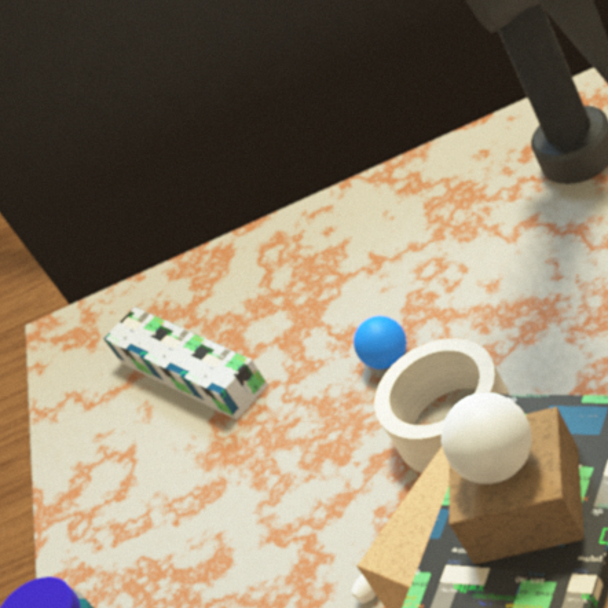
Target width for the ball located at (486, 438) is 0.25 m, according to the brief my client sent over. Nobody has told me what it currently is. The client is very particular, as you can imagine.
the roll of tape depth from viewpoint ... 1.4 m
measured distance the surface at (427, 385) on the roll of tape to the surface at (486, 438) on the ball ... 0.34 m
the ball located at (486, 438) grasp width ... 0.06 m
